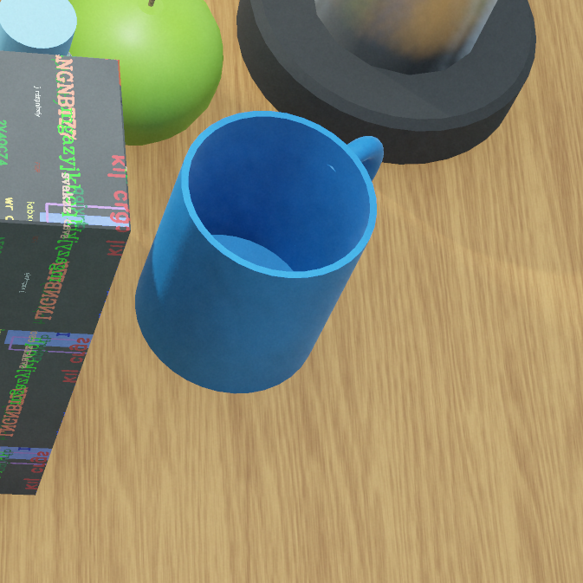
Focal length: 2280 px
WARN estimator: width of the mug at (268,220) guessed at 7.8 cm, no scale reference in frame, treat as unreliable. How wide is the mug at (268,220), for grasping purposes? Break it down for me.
Depth: about 94.3 cm
Opposite edges: (163, 214), (346, 284)
Size in the image = sqrt((346 - 163)^2 + (284 - 214)^2) = 196 px
Physical size = depth * size in the image / focal length = 94.3 * 196 / 2280 = 8.1 cm
